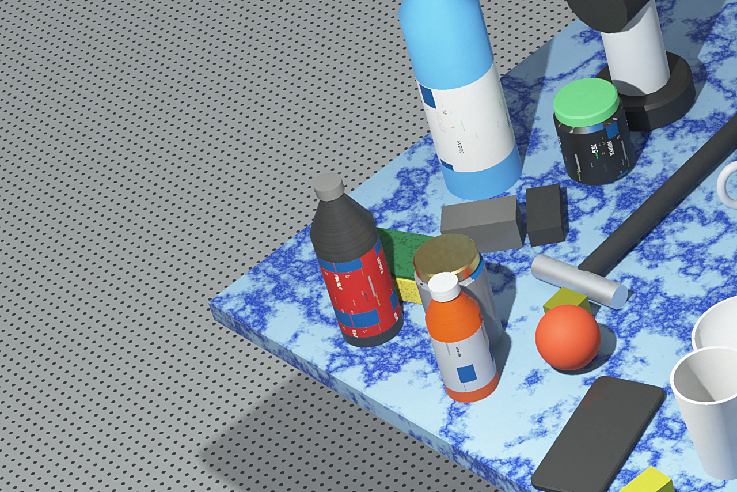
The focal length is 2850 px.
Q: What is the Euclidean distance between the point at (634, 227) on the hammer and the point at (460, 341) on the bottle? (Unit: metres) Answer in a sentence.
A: The distance from the point at (634, 227) on the hammer to the point at (460, 341) on the bottle is 0.28 meters.
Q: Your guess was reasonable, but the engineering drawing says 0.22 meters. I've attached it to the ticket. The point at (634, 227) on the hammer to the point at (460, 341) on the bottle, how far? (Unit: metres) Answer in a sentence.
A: The 3D distance between the point at (634, 227) on the hammer and the point at (460, 341) on the bottle comes to 0.22 meters.
